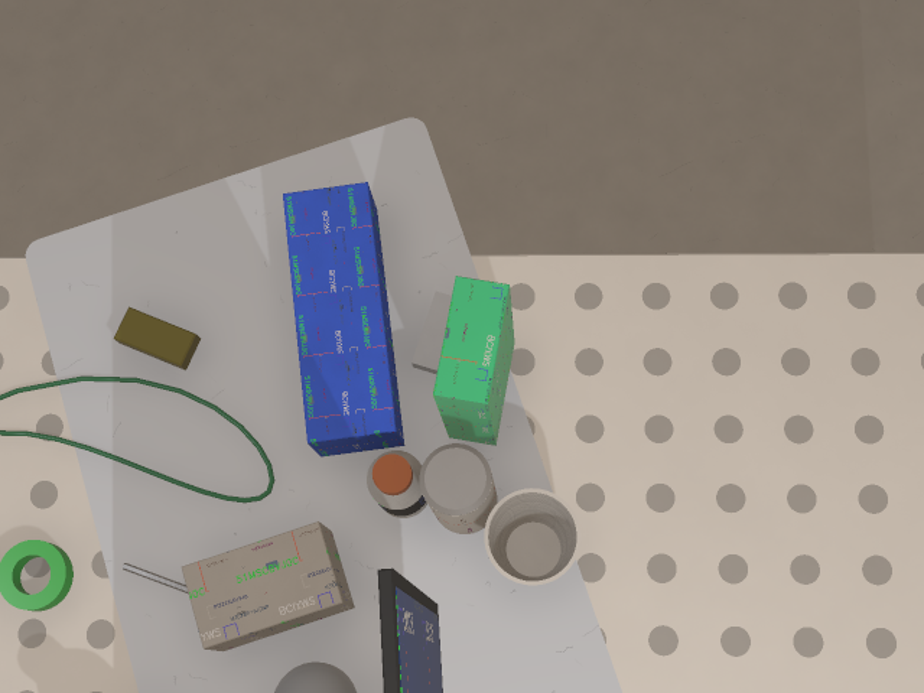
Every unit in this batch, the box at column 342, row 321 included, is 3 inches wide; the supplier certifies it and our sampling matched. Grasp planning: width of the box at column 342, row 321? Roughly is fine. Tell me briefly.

It's 3 inches.

